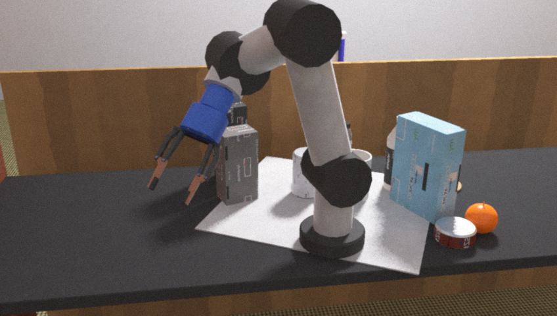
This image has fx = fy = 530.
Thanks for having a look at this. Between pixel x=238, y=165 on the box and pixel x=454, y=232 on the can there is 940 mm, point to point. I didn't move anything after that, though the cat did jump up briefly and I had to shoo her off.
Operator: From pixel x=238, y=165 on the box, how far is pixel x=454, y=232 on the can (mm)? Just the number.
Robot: 940
